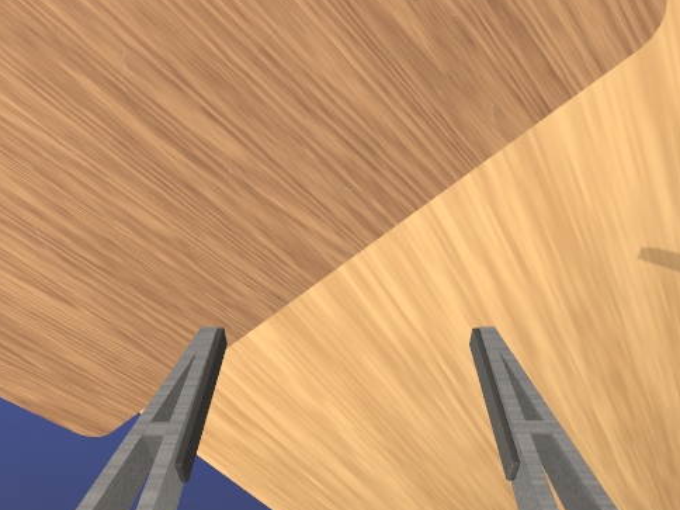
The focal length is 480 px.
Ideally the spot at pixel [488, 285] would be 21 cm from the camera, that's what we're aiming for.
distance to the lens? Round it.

23 cm

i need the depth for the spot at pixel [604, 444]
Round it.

31 cm

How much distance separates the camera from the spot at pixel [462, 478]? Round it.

33 cm

